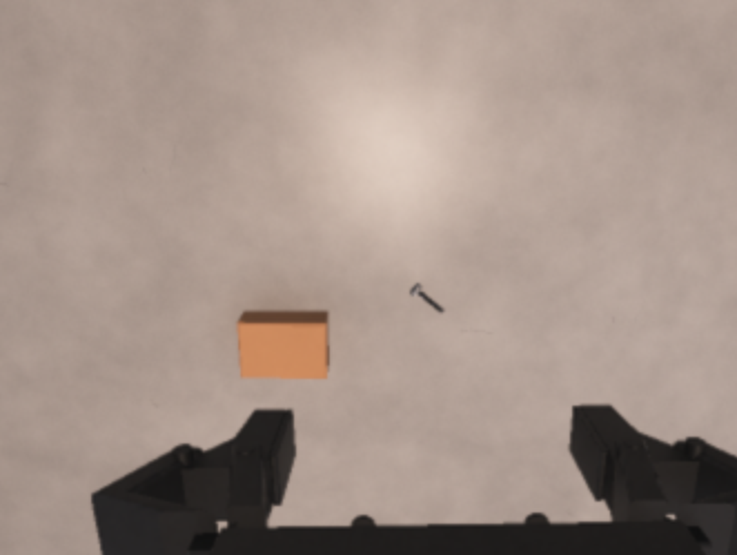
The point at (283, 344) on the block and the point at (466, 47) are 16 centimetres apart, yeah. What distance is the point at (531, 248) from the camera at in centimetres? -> 28.4 centimetres.
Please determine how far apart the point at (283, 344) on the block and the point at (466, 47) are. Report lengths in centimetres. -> 16 centimetres.
